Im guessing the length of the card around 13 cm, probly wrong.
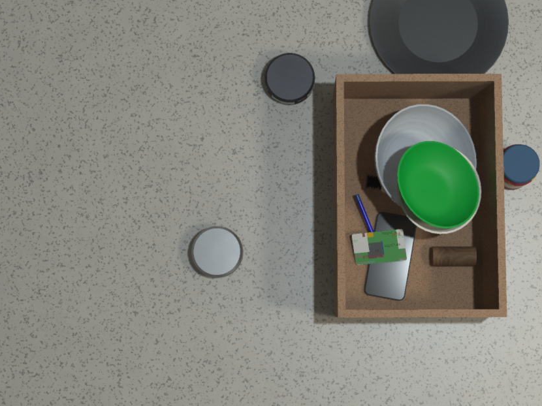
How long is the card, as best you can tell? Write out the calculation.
Depth ≈ 209.5 cm
Endpoints: (354, 249), (404, 244)
Size in the image = sqrt((404 - 354)^2 + (249 - 244)^2) = 50 px
Focal length ≈ 1260 px
Real size = depth * size in the image / focal length = 209.5 * 50 / 1260 = 8.3 cm
